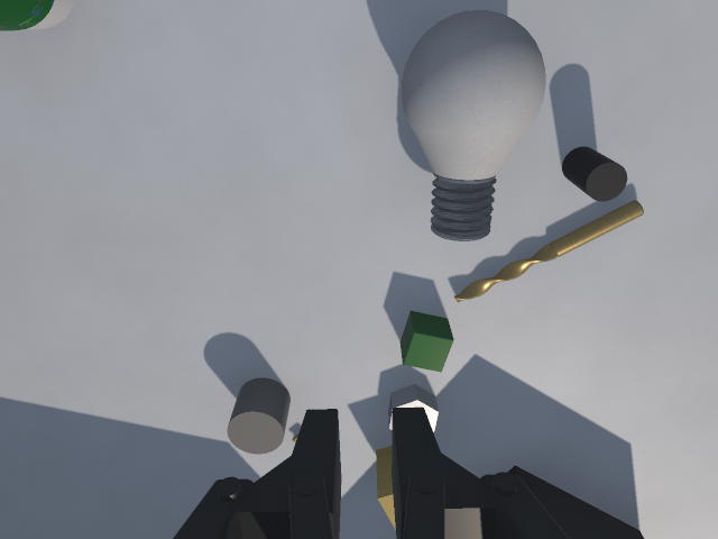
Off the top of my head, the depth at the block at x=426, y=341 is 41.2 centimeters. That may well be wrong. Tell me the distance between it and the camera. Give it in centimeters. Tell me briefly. 24.7 centimeters, roughly.
